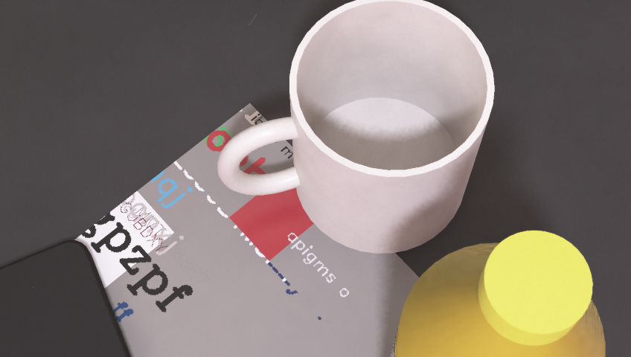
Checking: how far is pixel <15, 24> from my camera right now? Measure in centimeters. 58.1 cm.
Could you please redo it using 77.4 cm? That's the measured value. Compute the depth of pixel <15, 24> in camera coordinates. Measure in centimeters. 77.4 cm.
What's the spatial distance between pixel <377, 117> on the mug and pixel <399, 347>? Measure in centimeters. 28.5 cm.
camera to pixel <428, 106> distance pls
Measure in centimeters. 73 cm.
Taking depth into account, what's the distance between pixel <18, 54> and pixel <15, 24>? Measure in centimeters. 2.6 cm.
